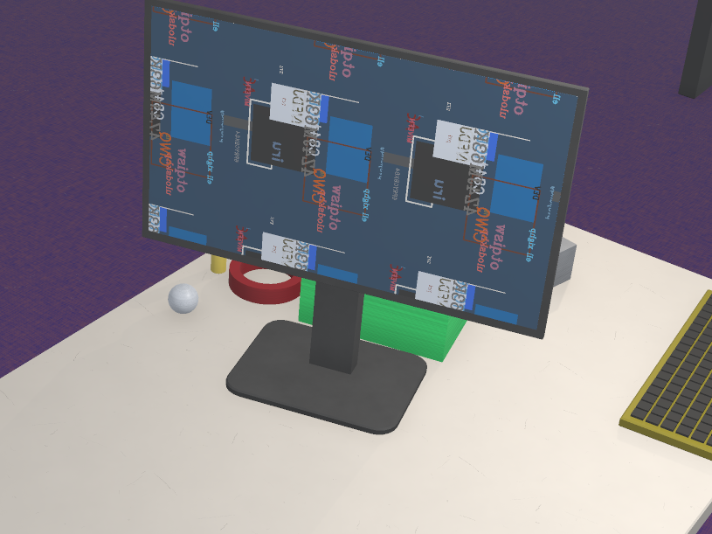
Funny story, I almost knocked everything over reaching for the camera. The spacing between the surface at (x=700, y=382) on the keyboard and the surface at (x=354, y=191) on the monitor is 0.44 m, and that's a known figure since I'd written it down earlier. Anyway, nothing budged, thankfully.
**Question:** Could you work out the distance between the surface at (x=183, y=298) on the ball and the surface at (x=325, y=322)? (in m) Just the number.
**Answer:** 0.18

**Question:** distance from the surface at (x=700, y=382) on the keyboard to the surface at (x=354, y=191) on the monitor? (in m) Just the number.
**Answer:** 0.44

